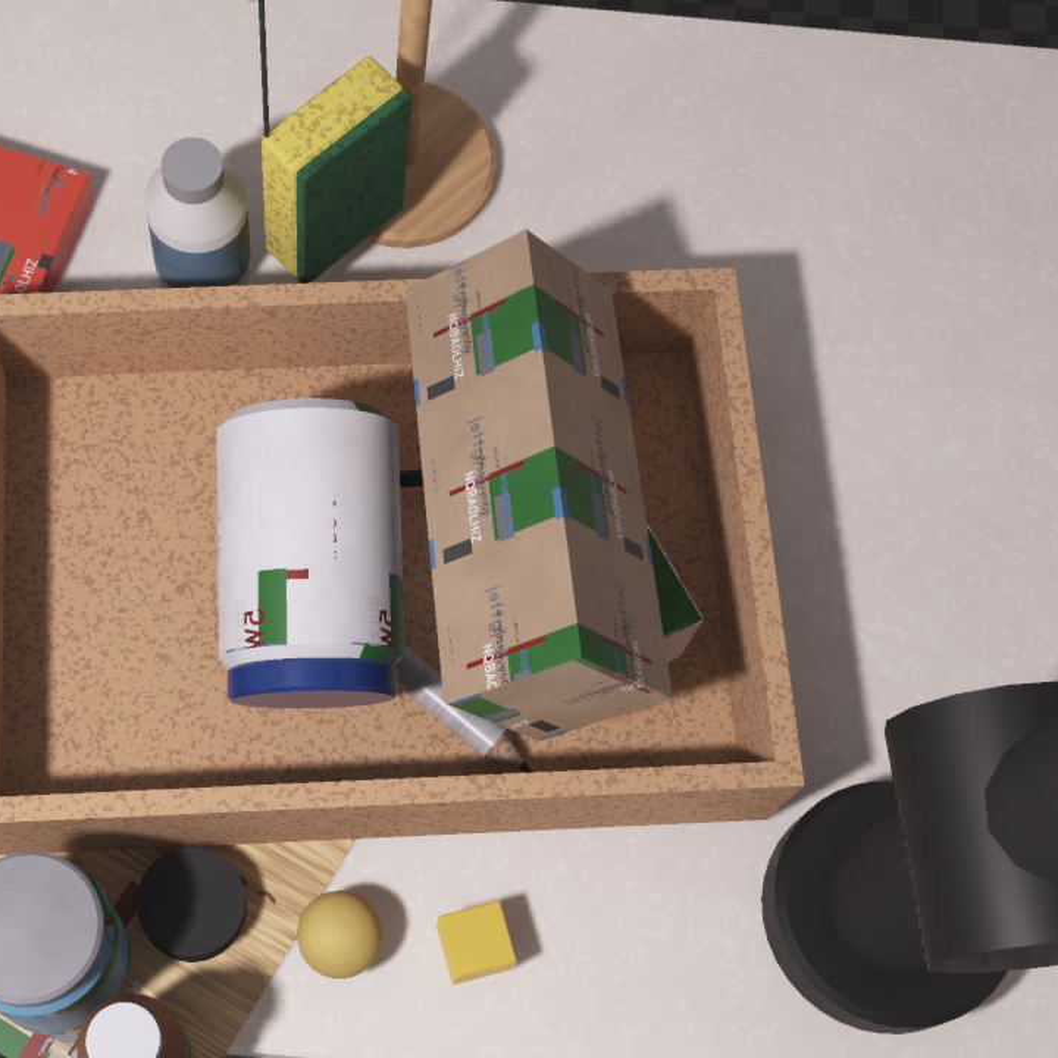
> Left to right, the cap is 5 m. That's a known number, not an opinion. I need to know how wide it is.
Roughly 5 cm. The 5 m figure must have the wrong number or unit.
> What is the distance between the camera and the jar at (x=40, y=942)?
Around 79.6 cm.
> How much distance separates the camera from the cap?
Around 88.8 cm.
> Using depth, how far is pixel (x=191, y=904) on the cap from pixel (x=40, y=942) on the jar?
Around 10.8 cm.
